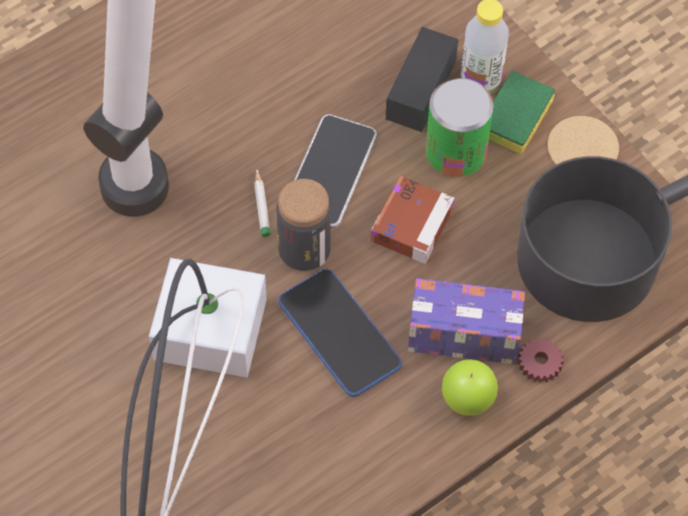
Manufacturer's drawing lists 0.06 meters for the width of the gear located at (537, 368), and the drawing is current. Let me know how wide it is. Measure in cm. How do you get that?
Physical size ≈ 6.0 cm (your figure)
So the width is 6.0 cm.
